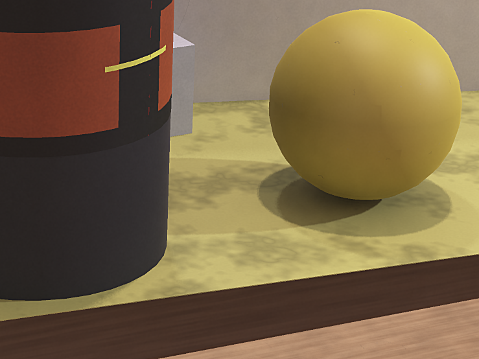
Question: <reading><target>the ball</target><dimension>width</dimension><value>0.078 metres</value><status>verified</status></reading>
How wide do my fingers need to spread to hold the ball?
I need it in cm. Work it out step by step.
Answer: Actual size ≈ 7.8 cm (given)
No estimate is needed, so the answer is 7.8 cm.
